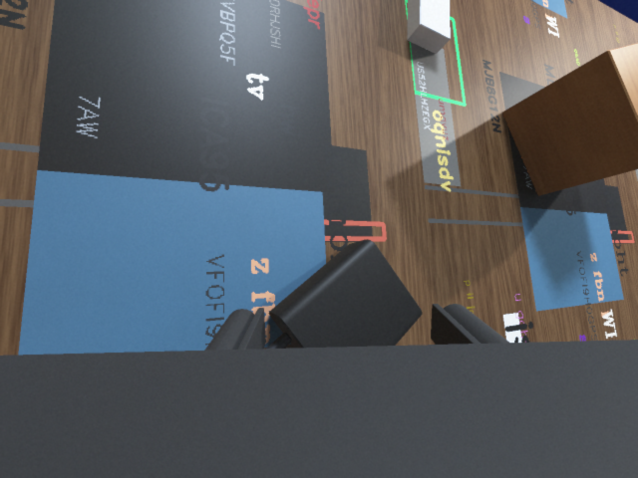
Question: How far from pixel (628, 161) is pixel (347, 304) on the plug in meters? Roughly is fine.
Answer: 0.17 meters.

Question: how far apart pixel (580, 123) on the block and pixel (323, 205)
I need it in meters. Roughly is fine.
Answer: 0.15 meters.

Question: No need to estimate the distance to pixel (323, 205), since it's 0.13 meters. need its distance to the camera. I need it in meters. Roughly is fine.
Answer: 0.13 meters.

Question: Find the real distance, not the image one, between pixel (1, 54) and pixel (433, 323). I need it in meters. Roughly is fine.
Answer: 0.17 meters.

